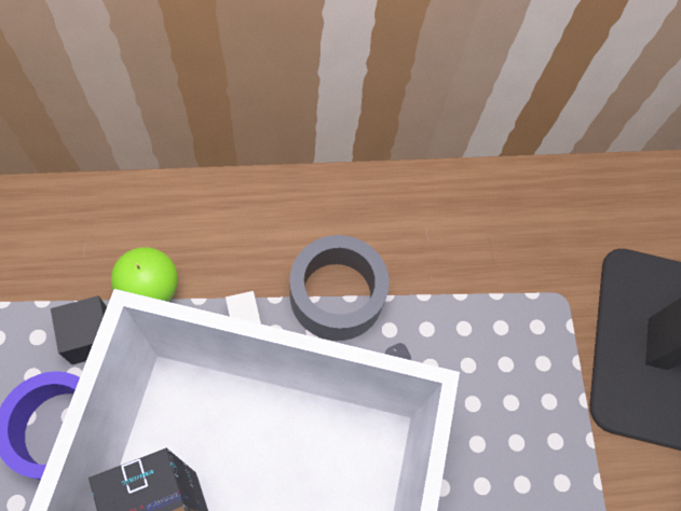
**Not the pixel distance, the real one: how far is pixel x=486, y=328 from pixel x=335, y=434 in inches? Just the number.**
8.2

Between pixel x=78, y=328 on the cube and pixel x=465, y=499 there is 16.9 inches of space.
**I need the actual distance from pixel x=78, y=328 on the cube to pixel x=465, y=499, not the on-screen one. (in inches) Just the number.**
16.9

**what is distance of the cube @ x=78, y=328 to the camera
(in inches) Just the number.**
27.6

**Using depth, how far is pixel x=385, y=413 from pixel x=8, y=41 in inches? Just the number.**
24.7

